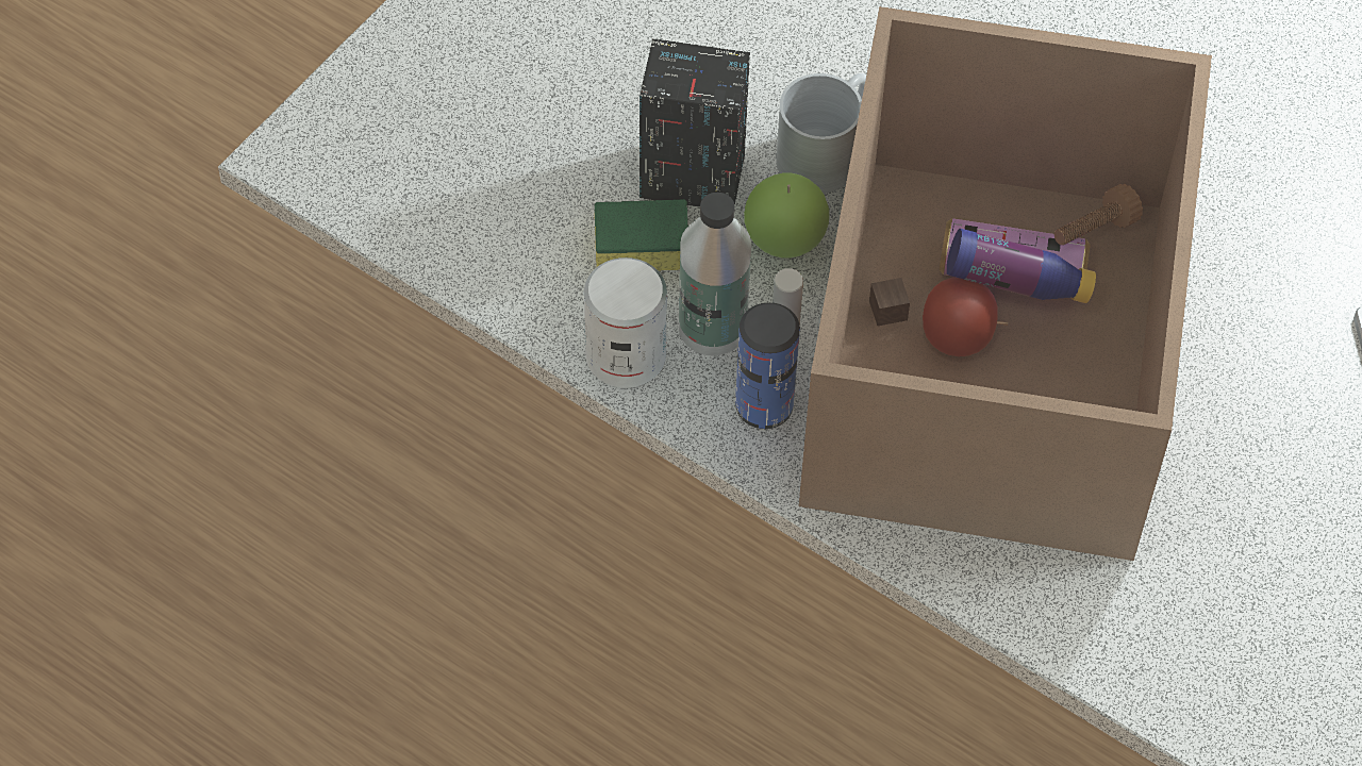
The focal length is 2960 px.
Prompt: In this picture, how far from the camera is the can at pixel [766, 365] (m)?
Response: Roughly 2.59 m.

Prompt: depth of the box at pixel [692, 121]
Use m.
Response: Roughly 2.71 m.

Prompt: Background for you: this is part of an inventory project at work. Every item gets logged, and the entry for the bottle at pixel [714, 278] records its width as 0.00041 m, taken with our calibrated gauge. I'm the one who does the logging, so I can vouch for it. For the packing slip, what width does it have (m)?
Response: I think there's been a mix-up: it looks like 0.06 m, not 0.00041 m.

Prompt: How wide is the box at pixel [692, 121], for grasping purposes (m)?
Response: Roughly 0.1 m.

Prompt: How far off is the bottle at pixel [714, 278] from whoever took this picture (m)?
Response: Roughly 2.62 m.

